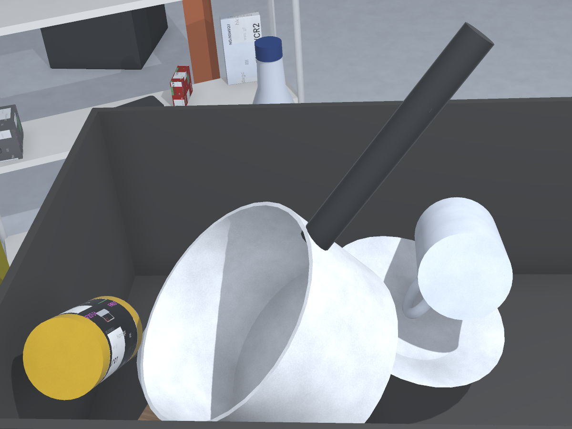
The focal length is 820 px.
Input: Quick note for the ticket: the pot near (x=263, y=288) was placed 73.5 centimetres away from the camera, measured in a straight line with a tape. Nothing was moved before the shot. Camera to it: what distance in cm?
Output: 73.5 centimeters
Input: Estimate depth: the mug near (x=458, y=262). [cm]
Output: ~73.8 centimeters
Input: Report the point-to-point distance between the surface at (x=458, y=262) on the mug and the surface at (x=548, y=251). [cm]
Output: ~27 centimeters
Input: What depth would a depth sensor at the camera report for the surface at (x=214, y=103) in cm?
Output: ~215 centimeters
